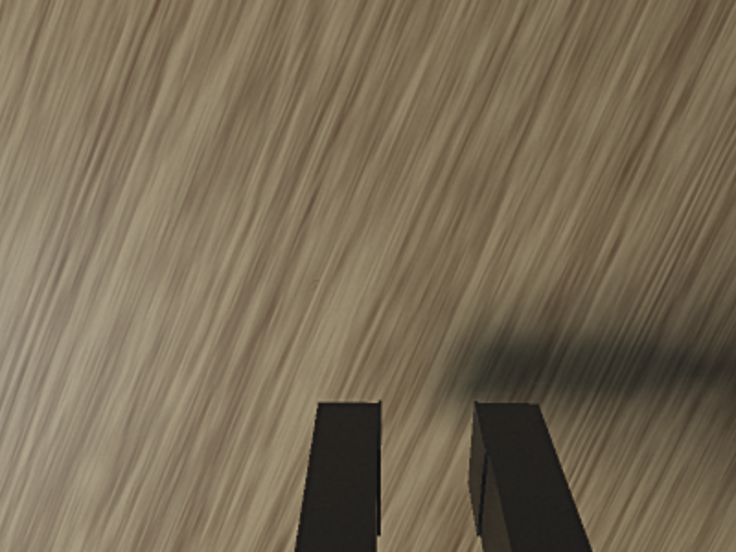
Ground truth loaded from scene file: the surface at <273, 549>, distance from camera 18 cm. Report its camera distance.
18 cm

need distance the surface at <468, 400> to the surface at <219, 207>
roughly 8.4 cm

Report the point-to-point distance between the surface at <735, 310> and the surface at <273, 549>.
roughly 14.3 cm

